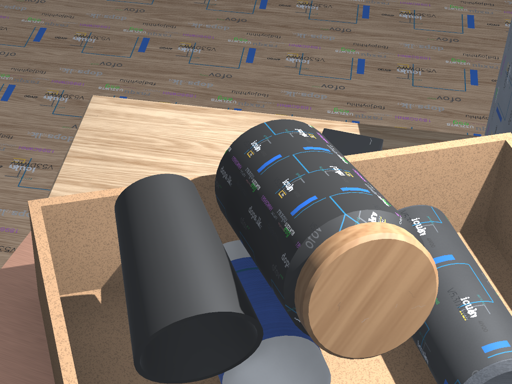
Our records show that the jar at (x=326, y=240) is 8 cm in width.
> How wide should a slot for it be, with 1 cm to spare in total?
9 cm
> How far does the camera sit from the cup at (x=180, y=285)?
about 58 cm
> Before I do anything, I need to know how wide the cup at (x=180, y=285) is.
about 6 cm
